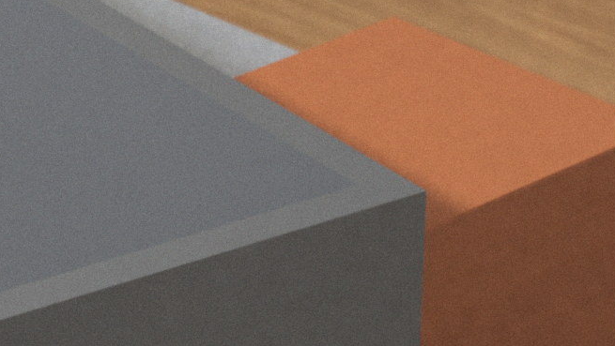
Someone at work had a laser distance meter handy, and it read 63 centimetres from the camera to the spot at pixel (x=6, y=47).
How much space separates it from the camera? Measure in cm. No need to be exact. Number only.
63
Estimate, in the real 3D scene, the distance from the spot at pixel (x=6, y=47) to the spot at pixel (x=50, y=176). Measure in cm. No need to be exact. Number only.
2
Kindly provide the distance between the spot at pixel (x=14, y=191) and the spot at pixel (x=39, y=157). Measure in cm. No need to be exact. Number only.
1
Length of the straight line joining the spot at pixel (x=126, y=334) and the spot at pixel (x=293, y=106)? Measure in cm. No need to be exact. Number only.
10
